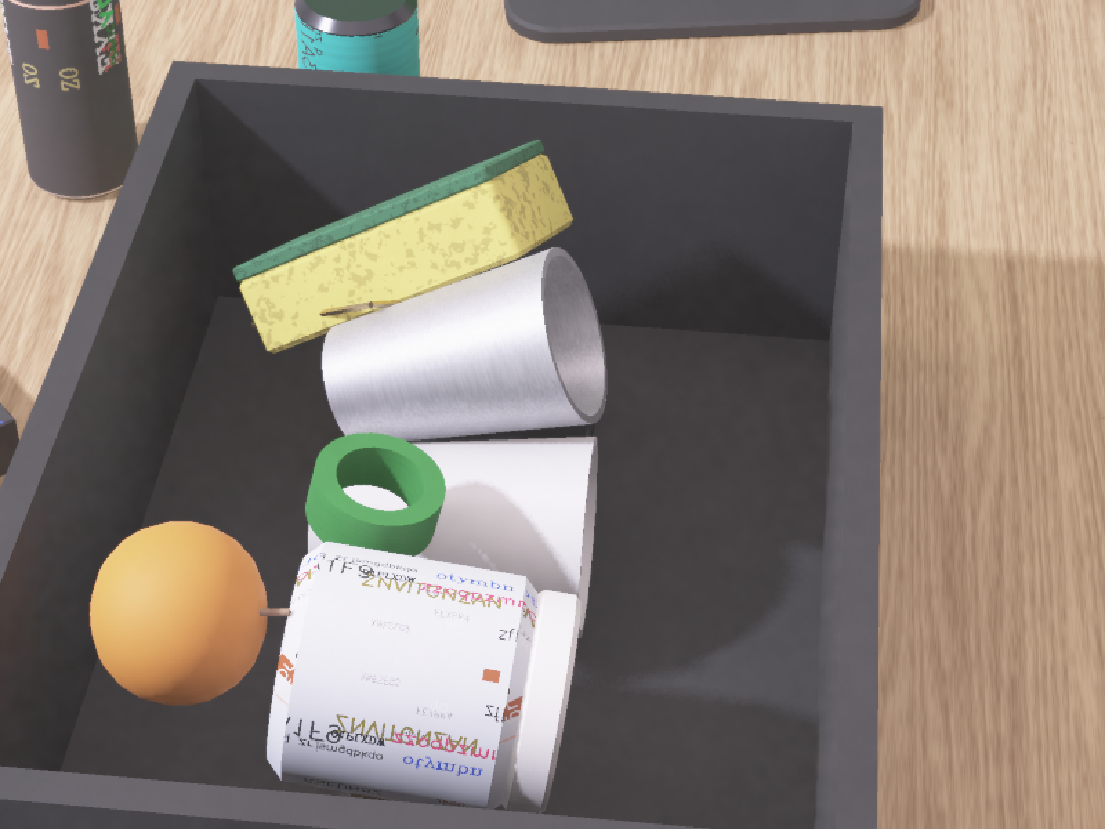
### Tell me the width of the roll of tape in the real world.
1.9 inches

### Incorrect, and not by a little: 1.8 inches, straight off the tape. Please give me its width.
1.8 inches

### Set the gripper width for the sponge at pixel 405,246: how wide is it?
1.4 inches

